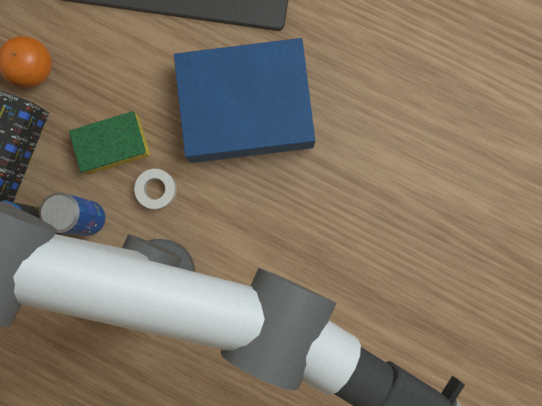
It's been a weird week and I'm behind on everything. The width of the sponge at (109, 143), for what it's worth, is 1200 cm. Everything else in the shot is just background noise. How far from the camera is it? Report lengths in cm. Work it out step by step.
1200 cm can't be right, so I'll go by the picture.
Physical size ~ 6.9 cm
Edge pixels: (102, 120), (116, 166)
Size in the image = sqrt((116 - 102)**2 + (166 - 120)**2) = 48 px
Focal length ~ 660 px
Distance = focal length * physical size / size in the image = 660 * 6.9 / 48 = 94.9 cm
